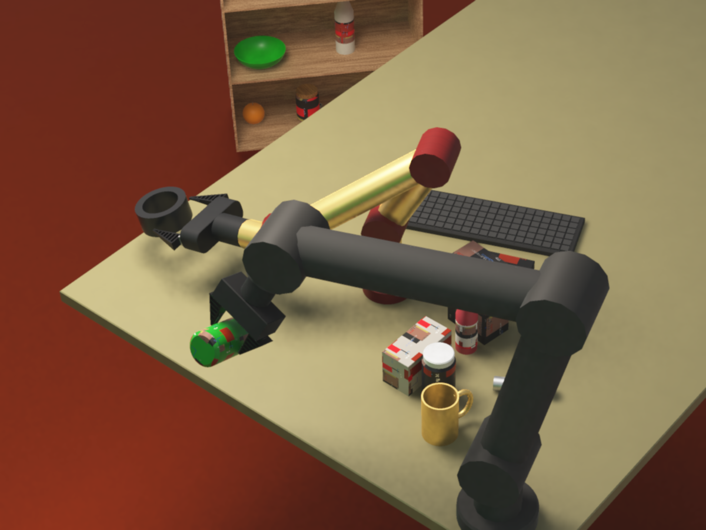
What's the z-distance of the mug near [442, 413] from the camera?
8.6 ft.
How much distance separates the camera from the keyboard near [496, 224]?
10.3 ft.
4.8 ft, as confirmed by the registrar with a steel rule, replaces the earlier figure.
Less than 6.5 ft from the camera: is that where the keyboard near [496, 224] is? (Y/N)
Y.
